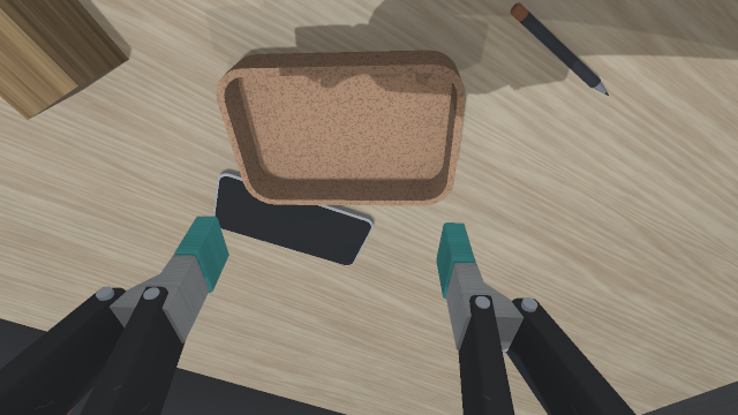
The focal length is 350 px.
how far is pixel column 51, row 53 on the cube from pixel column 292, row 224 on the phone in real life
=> 21cm
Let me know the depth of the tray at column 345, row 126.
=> 28.4cm
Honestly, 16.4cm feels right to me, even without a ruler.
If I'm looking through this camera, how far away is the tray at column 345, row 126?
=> 28.4cm
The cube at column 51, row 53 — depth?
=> 21.2cm
